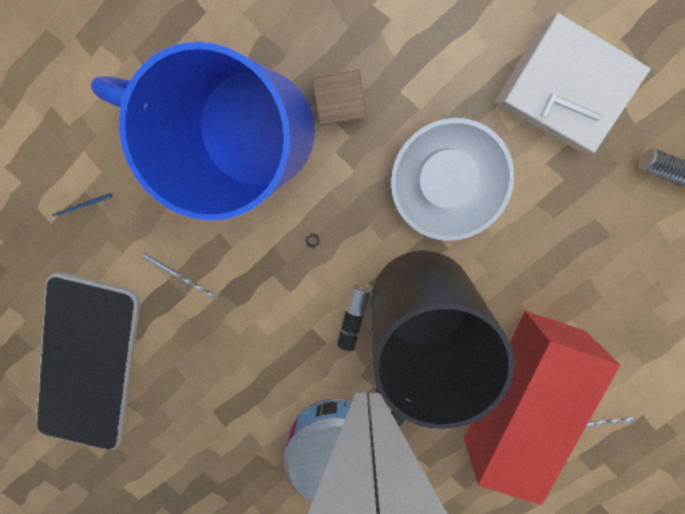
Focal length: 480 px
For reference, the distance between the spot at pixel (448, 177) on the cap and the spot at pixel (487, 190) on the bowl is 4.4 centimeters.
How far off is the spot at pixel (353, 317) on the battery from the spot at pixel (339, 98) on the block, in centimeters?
19.8
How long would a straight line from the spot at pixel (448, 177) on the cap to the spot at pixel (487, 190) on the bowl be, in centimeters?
4.4
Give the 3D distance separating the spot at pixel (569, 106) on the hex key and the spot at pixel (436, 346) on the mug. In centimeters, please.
23.7
